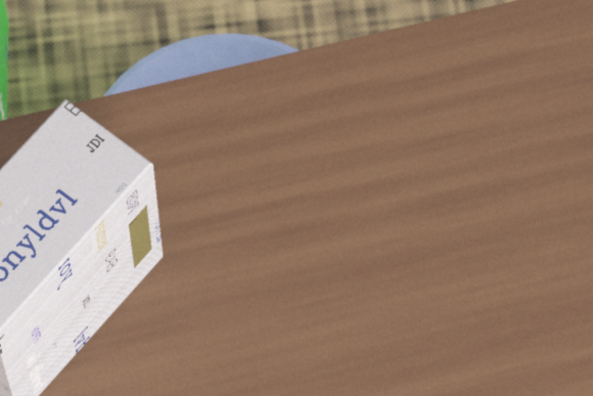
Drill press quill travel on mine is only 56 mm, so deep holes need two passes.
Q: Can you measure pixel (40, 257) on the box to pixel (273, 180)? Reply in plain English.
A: Pixel (40, 257) on the box and pixel (273, 180) are 129 mm apart.
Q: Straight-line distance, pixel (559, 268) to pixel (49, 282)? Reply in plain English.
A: The straight-line distance between pixel (559, 268) and pixel (49, 282) is 197 mm.
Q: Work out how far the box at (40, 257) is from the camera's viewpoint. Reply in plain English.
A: The box at (40, 257) sits 834 mm from the camera.
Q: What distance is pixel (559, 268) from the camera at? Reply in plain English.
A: The distance between the lens and pixel (559, 268) is 921 mm.
